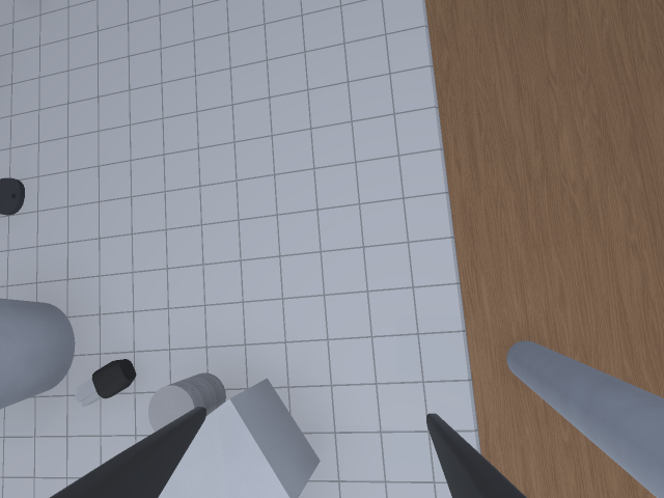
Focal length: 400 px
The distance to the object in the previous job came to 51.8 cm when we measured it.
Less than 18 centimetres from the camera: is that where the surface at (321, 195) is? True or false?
False.
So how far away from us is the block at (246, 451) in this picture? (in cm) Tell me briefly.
The block at (246, 451) is at a depth of 17.2 centimetres.
